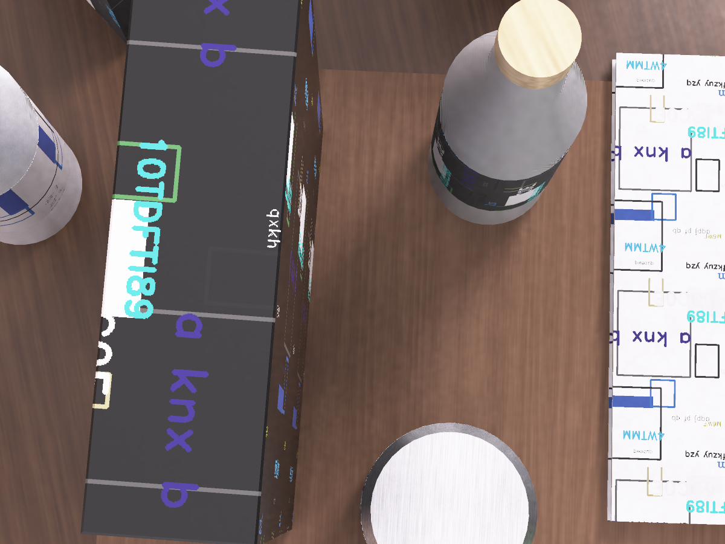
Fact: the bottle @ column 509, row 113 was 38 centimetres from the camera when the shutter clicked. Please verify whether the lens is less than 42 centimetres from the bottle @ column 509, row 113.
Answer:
yes
